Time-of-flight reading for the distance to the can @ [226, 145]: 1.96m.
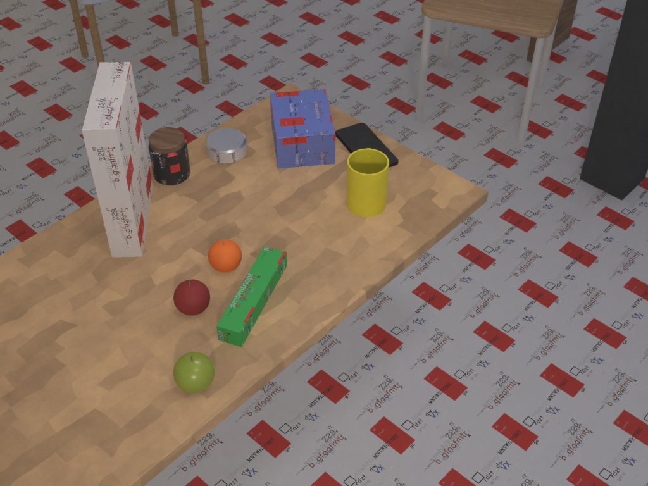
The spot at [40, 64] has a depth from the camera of 3.82m.
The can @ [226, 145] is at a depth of 1.96m.
